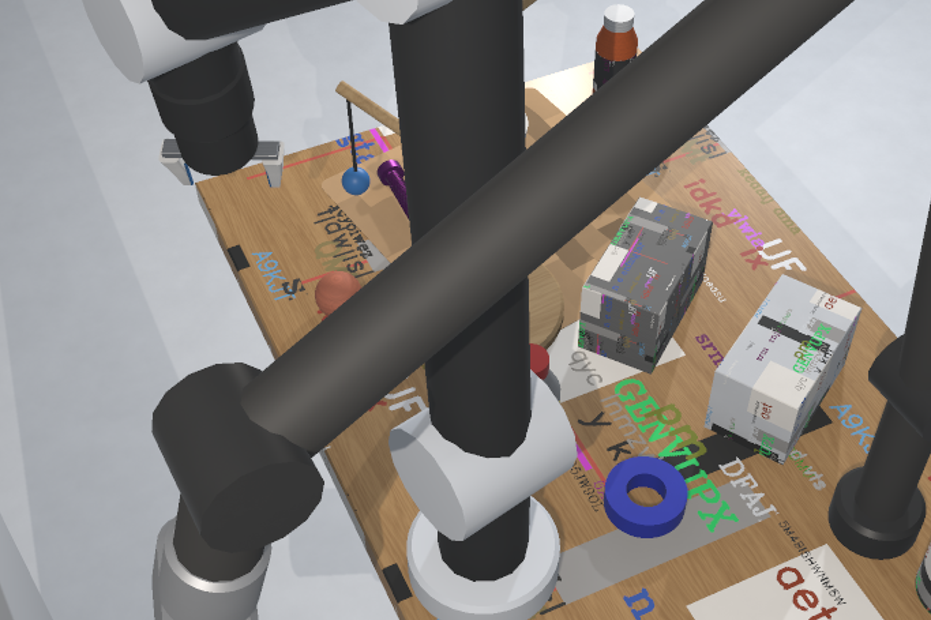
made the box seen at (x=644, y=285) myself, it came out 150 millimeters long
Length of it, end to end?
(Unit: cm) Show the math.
True span = 15.0 cm (as stated)
So the length is 15.0 cm.
